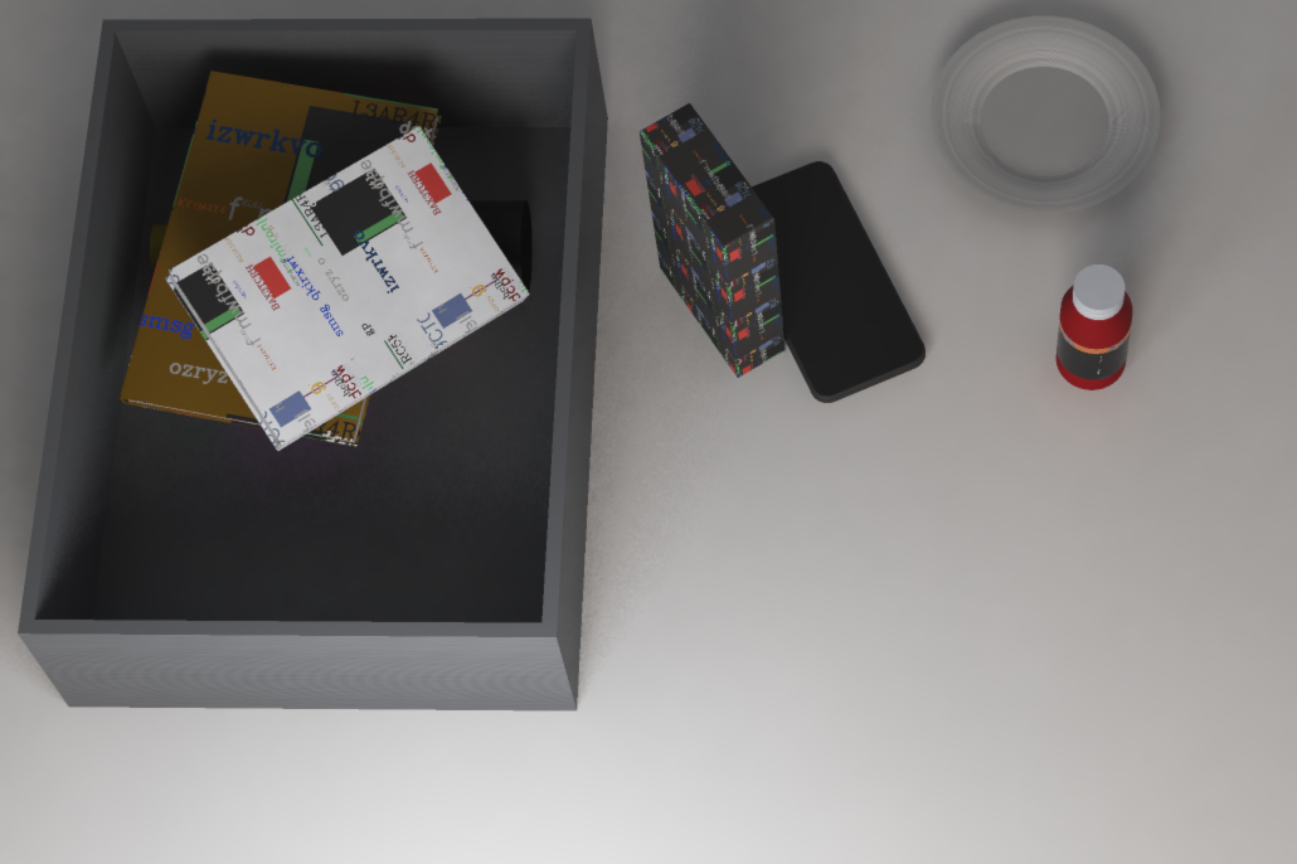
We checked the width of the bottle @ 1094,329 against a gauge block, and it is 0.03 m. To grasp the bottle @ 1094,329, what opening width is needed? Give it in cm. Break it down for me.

True span ≈ 3.0 cm (your figure)
There's nothing to calculate: the width is 3.0 cm.
